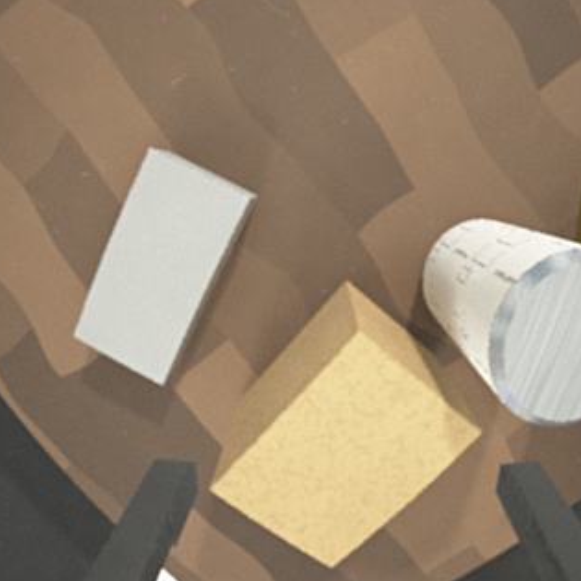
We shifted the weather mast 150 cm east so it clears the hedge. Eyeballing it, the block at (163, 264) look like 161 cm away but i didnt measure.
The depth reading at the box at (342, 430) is 19 cm.
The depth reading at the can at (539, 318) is 15 cm.
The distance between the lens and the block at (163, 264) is 25 cm.
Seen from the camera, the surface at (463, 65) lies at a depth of 25 cm.
